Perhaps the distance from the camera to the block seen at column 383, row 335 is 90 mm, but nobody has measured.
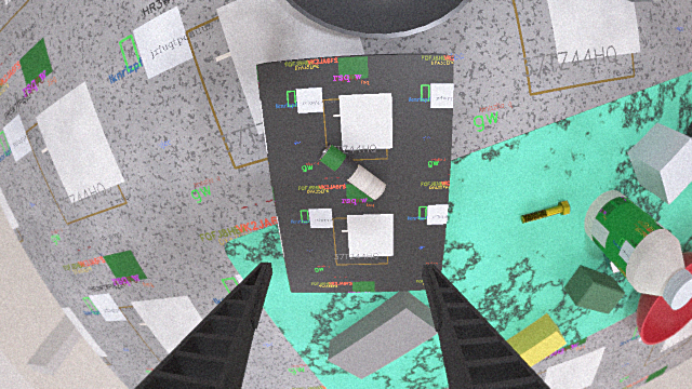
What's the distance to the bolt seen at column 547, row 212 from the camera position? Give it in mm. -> 279 mm
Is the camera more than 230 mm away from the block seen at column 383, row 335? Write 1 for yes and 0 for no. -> 1
